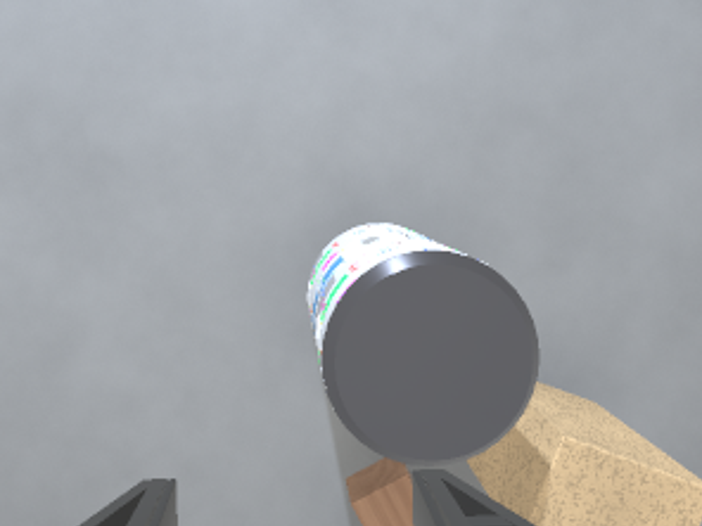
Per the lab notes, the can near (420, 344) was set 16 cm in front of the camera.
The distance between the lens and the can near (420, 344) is 16 cm.
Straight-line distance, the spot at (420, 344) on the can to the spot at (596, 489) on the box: 8 cm.
